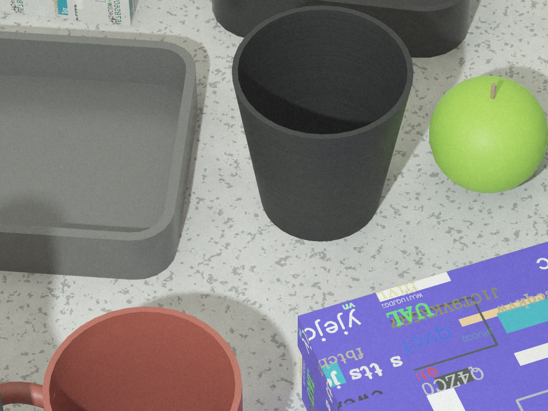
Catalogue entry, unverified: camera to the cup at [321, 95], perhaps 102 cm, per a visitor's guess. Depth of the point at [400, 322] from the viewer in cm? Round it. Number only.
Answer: 102
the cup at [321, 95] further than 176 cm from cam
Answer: No
